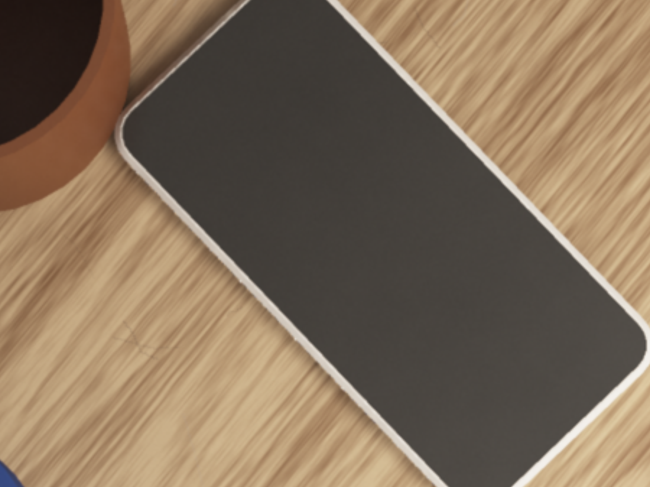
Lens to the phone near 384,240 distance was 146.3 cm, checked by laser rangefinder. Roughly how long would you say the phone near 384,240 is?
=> 20.4 cm
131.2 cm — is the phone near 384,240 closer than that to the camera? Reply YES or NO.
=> NO
